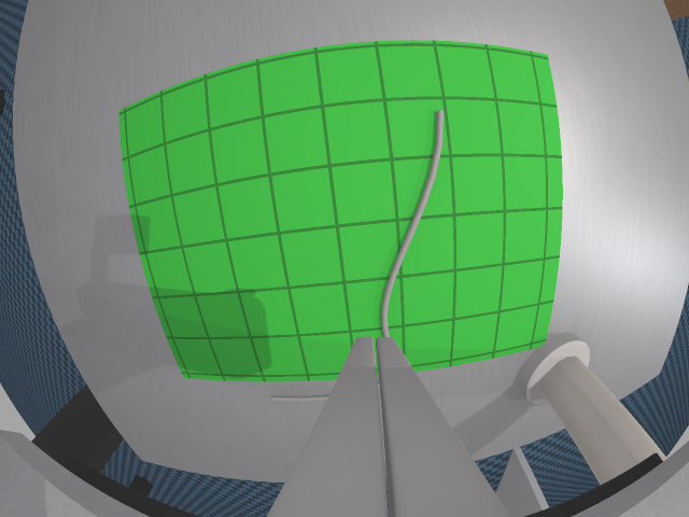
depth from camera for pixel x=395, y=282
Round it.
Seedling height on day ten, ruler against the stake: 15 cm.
23 cm

